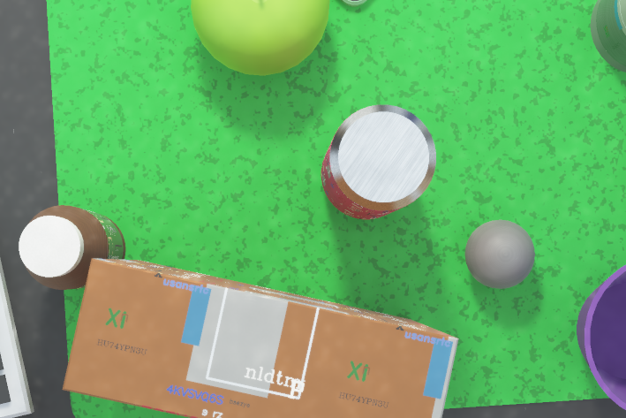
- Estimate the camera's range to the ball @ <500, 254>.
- 771 millimetres
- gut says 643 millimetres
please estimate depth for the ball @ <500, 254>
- 771 millimetres
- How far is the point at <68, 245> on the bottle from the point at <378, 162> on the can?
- 157 millimetres
